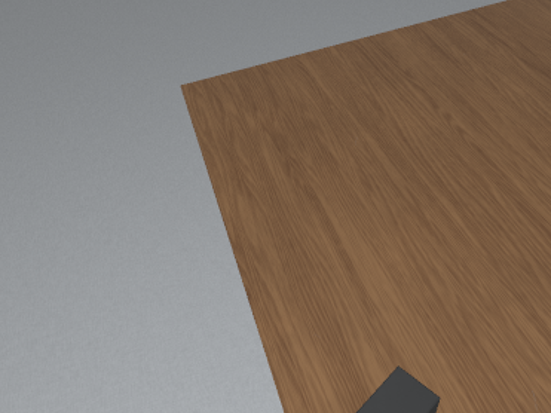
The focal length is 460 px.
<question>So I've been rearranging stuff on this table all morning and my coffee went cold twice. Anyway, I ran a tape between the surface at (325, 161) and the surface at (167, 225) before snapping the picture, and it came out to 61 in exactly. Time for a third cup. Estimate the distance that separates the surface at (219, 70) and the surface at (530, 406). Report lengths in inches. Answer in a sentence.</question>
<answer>The vector from the surface at (219, 70) to the surface at (530, 406) has a length of 113.6 in.</answer>
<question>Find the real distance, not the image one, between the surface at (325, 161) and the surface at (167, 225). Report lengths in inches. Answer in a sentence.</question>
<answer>In the real scene, the surface at (325, 161) and the surface at (167, 225) are separated by 61 in, point to point.</answer>
